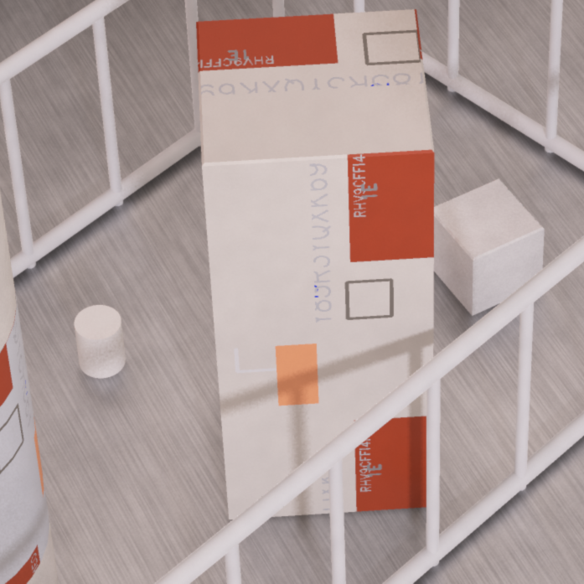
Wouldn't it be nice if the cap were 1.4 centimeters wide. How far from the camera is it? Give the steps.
Real size ≈ 1.8 cm
Edge pixels: (77, 344), (123, 338)
Size in pixels = √((123 − 77)² + (344 − 338)²) = 46 px
Focal length ≈ 2820 px
Depth = focal length × real size ÷ size in pixels = 2820 × 1.8 ÷ 46 = 110.3 cm
